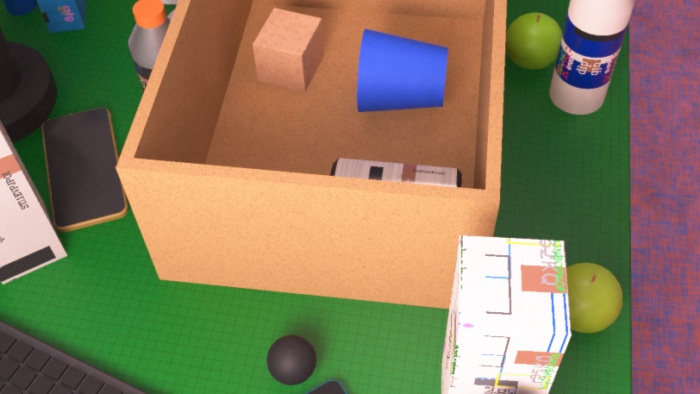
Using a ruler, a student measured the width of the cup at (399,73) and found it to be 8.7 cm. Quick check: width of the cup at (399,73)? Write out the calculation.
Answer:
True size ≈ 8.7 cm (from the question)
No estimate is needed, so the answer is 8.7 cm.
